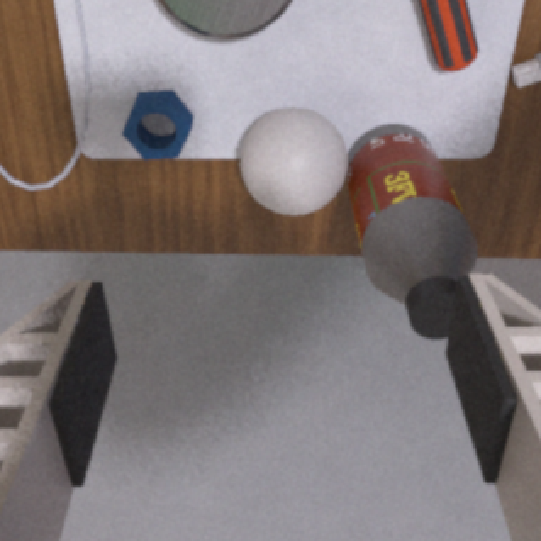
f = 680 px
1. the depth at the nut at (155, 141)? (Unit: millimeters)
434mm.
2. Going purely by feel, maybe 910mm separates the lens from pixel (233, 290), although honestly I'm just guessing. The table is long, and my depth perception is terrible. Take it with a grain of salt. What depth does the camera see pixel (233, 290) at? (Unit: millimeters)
935mm.
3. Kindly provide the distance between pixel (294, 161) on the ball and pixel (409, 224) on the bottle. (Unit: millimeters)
77mm.
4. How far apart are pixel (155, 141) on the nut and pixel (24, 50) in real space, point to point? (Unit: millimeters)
96mm.
